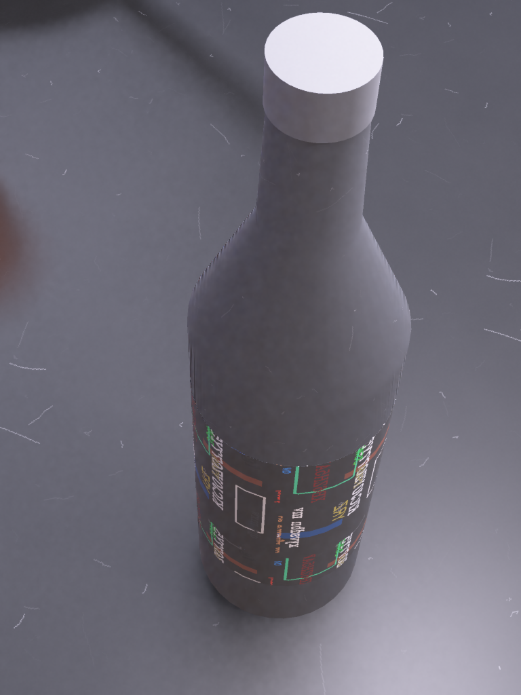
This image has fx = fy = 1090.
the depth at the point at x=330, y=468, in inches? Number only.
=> 15.2
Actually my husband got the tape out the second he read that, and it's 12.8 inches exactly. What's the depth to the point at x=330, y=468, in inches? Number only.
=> 12.8
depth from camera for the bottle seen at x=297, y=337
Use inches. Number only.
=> 11.1
